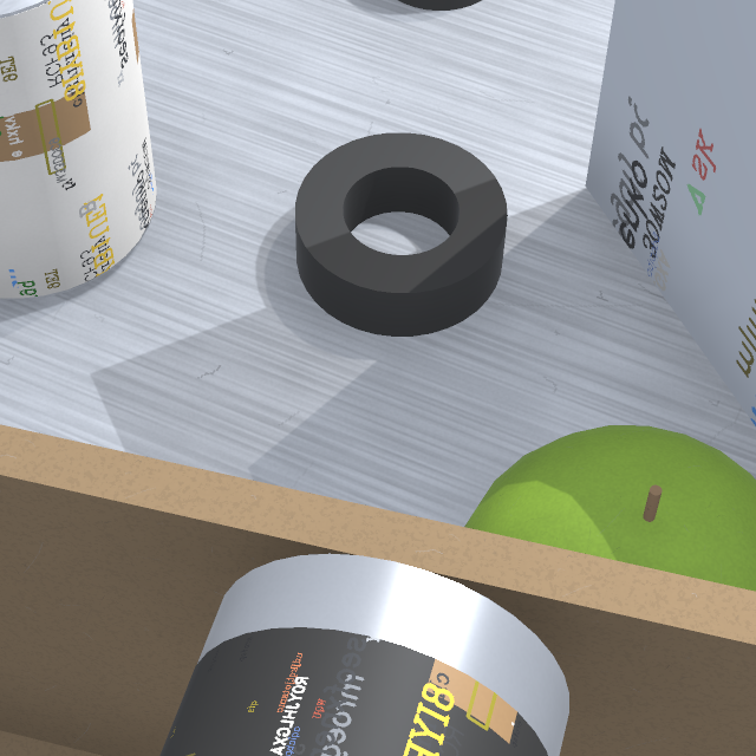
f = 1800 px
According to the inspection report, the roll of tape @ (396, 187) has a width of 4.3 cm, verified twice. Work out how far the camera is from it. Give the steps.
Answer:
Real size ≈ 4.3 cm (given)
Endpoints: (295, 234), (504, 234)
Size in pixels = 504 - 295 = 209 px
Distance = focal length * real size / size in pixels = 1800 * 4.3 / 209 = 37.0 cm
